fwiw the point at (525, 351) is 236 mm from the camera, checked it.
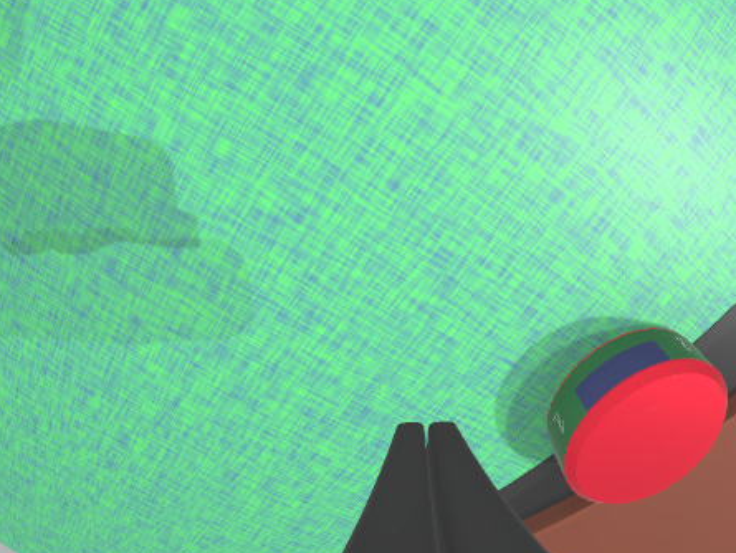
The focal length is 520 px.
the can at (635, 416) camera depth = 207 mm
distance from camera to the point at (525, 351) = 236 mm
